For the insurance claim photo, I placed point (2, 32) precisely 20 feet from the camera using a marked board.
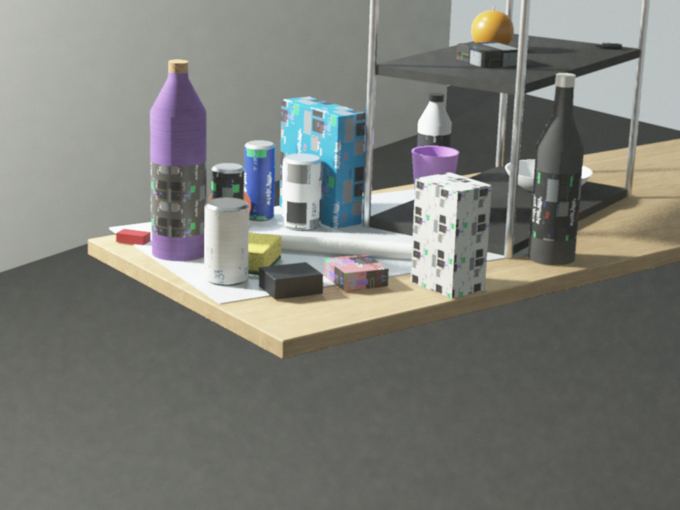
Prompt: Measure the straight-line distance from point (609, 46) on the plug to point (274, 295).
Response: 4 feet

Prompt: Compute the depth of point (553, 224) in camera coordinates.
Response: 10 feet

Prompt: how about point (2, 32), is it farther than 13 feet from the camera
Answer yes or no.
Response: yes

